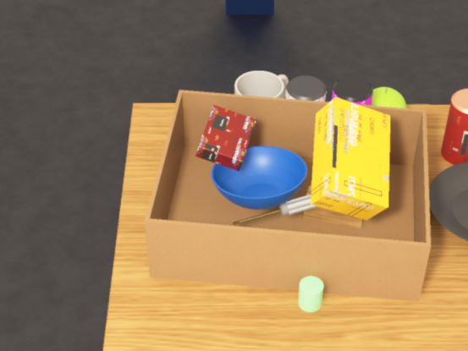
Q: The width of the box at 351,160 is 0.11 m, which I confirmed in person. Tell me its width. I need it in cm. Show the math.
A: True span = 11.0 cm, as given
So the width is 11.0 cm.
